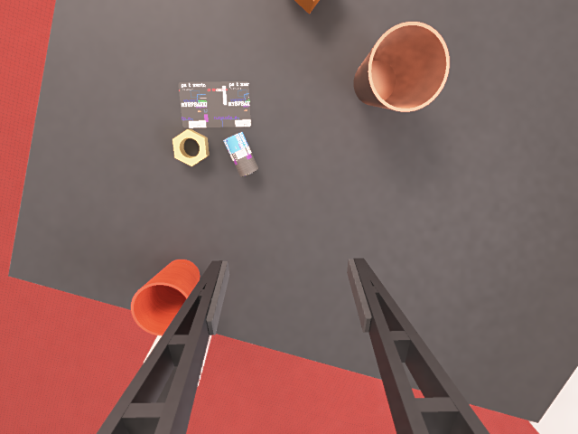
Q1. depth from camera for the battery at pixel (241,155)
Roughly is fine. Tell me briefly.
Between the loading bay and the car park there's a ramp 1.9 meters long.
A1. The range from the camera to the battery at pixel (241,155) is 0.4 meters.

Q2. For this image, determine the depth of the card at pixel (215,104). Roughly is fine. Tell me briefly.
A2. The card at pixel (215,104) is at a depth of 0.4 meters.

